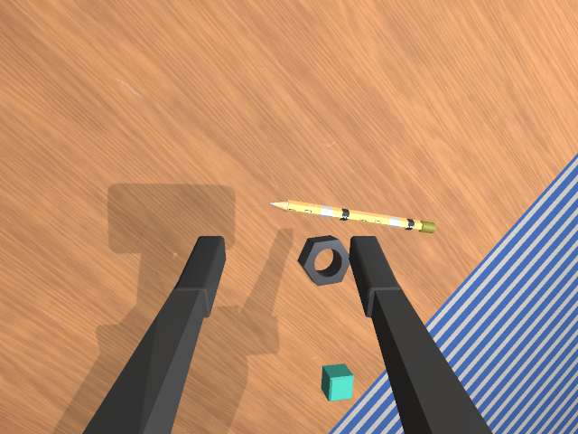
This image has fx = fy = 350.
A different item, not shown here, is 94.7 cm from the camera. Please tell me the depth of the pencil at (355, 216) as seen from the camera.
25.8 cm
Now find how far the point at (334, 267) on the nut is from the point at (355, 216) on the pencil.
4.1 cm
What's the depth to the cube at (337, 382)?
26.1 cm
